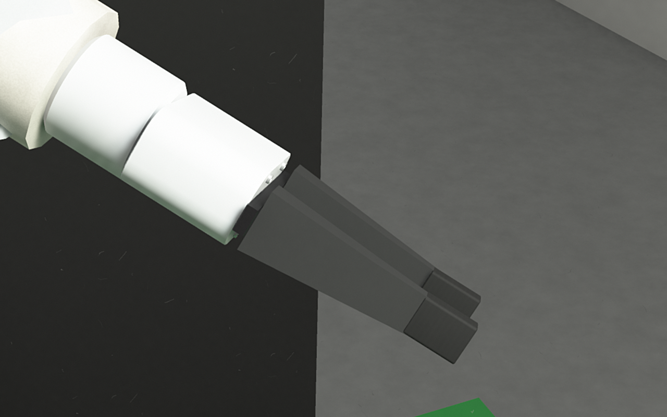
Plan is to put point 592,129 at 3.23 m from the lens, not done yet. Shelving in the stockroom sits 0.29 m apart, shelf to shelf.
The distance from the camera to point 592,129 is 3 m.
